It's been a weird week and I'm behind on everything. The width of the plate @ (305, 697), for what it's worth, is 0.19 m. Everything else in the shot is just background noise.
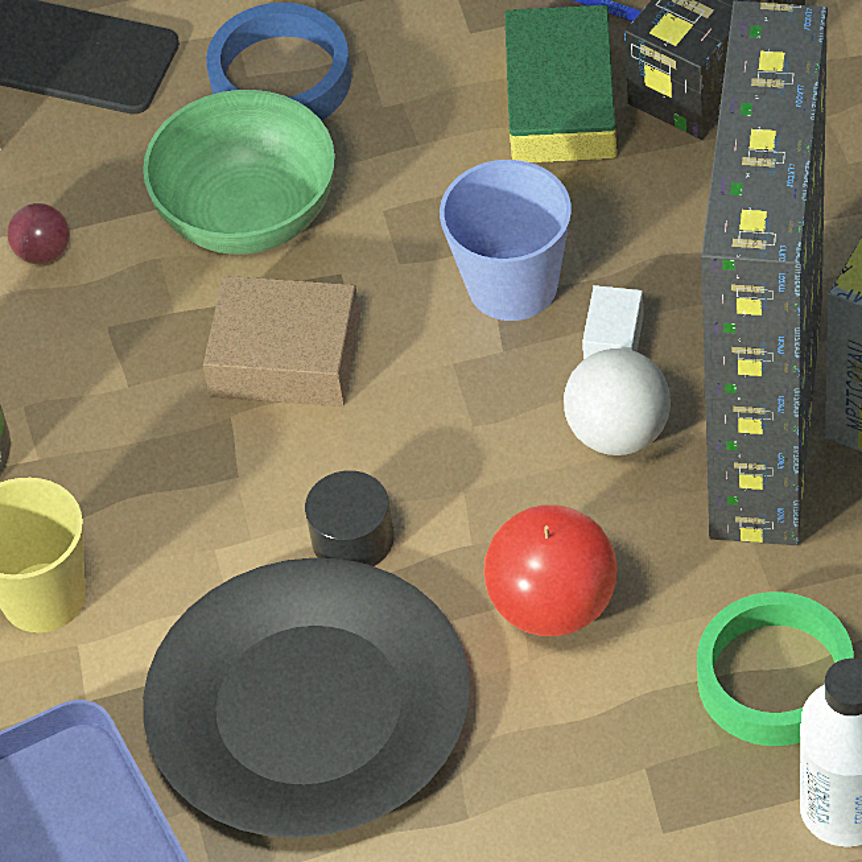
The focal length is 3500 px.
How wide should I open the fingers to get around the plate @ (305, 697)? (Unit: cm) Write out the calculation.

Actual span = 19.0 cm (as stated)
There's nothing to calculate: the width is 19.0 cm.
